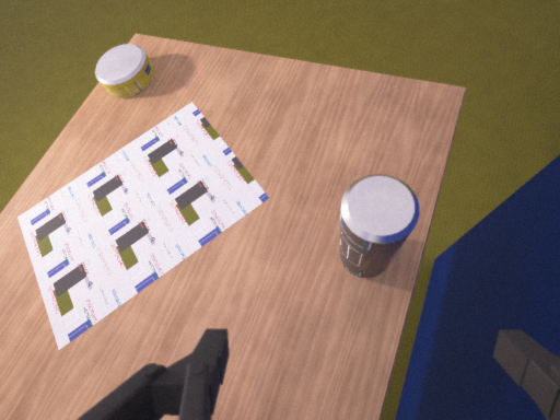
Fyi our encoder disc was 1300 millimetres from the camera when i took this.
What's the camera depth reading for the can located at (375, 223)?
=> 208 millimetres
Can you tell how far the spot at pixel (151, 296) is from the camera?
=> 356 millimetres
